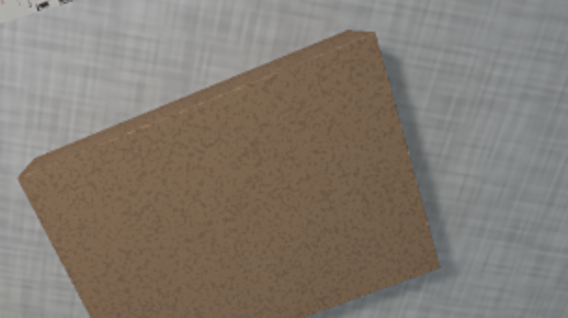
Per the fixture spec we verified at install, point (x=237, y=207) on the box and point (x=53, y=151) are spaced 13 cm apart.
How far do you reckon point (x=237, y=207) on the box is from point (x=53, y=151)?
I get 13 cm.
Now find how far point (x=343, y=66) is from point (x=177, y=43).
It comes to 10.6 cm.
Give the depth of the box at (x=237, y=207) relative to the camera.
32.6 cm from the camera.
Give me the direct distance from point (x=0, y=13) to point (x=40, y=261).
I get 17.4 cm.
